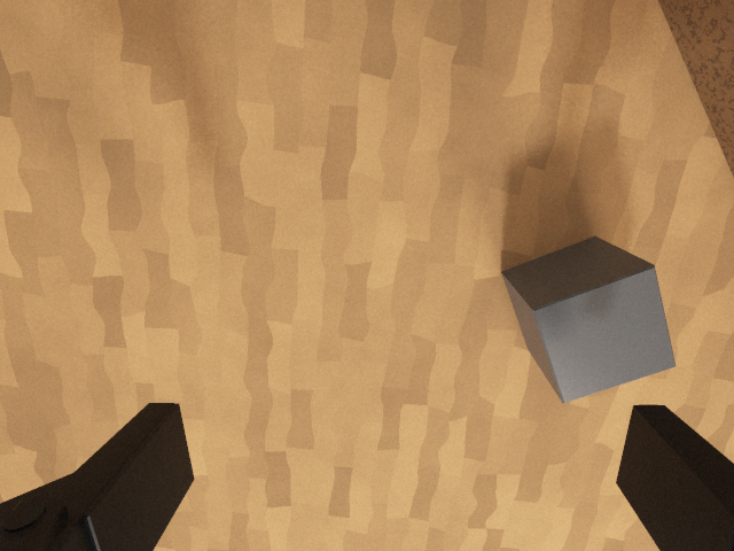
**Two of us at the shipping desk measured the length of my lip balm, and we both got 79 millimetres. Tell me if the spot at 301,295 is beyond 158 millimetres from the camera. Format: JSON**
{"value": false}

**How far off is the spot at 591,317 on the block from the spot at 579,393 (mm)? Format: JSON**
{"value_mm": 23}

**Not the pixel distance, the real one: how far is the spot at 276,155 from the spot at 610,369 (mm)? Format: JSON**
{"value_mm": 112}

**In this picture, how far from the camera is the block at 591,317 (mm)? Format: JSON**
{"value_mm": 101}

